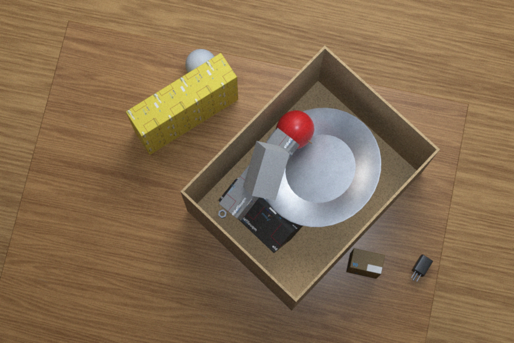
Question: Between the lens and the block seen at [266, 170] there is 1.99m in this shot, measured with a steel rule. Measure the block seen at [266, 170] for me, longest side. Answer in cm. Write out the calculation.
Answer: Distance from the camera = 199.0 cm (as stated)
Edge pixels: (258, 197), (273, 144)
Size in pixels = √((273 − 258)² + (197 − 144)²) = 55 px
Focal length ≈ 1050 px
True size = distance from the camera × size in pixels / focal length = 199.0 × 55 / 1050 = 10.4 cm
